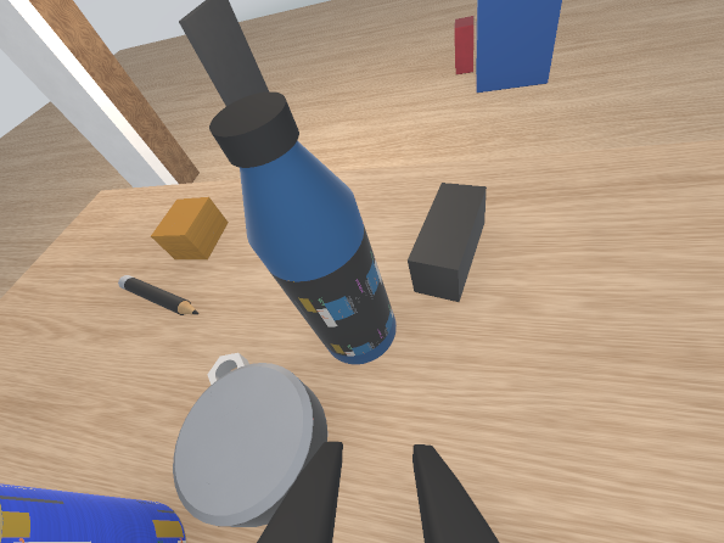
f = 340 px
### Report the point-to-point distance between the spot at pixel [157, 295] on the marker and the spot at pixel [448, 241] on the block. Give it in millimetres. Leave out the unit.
259

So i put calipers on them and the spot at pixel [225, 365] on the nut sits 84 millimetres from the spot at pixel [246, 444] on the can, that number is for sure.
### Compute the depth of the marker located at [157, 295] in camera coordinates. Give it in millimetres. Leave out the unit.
328

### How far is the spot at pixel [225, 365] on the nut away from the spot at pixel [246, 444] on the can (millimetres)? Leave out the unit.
84

